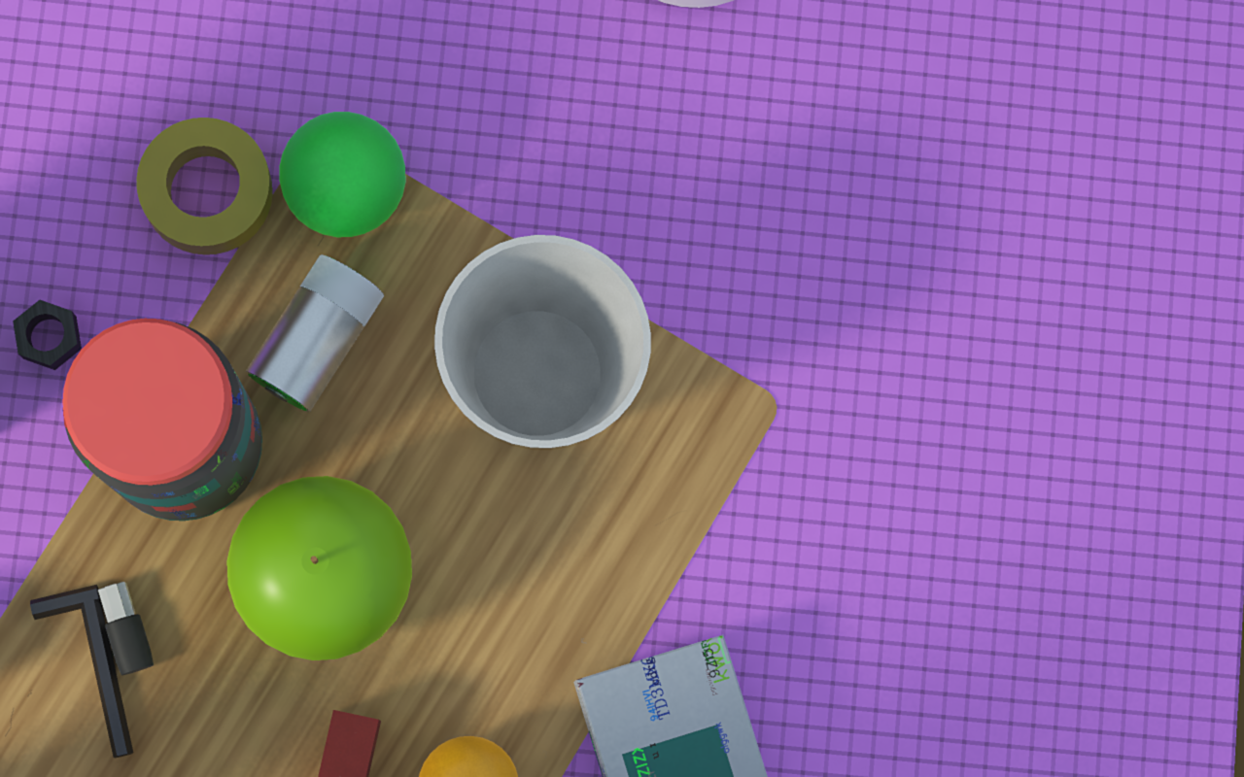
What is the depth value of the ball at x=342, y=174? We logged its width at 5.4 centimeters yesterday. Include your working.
Real size ≈ 5.4 cm (your figure)
Endpoints: (279, 174), (404, 174)
Apparent size = 404 - 279 = 125 px
Focal length ≈ 2500 px
Depth = focal length * real size / apparent size = 2500 * 5.4 / 125 = 108.0 cm
